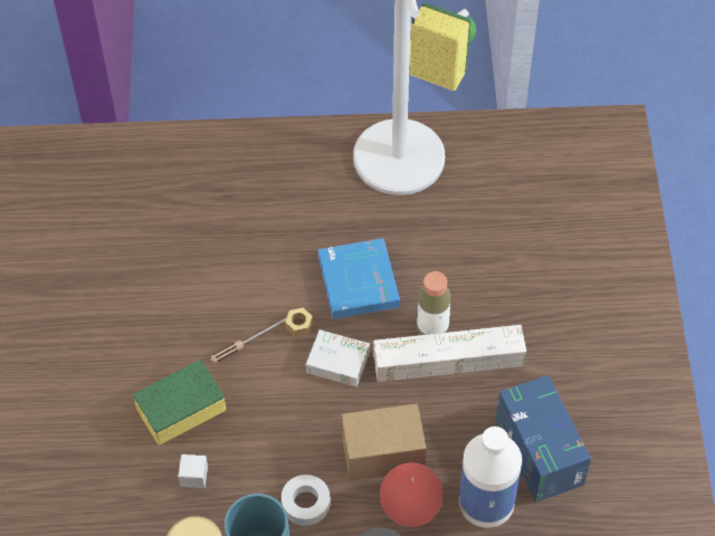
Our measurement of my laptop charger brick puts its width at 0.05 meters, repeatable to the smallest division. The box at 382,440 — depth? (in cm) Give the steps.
True span ≈ 10.0 cm
Opposite edges: (344, 447), (423, 436)
Apparent span = sqrt((423 - 344)^2 + (447 - 436)^2) = 80 px
Focal length ≈ 1650 px
Depth = focal length * true span / apparent span = 1650 * 10.0 / 80 = 206.2 cm
